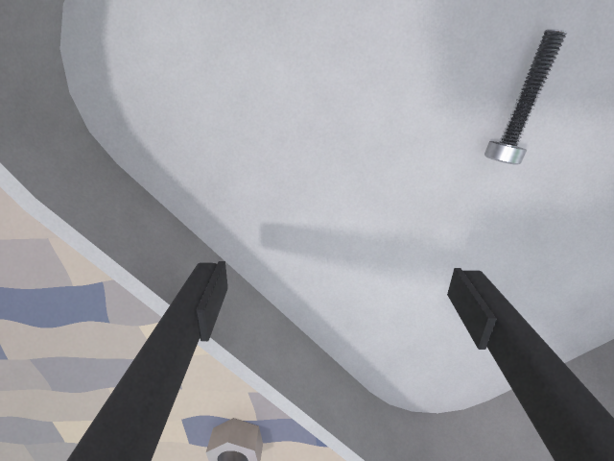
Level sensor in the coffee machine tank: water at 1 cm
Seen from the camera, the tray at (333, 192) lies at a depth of 12 cm.
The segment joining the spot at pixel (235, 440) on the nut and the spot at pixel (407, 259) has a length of 13 cm.
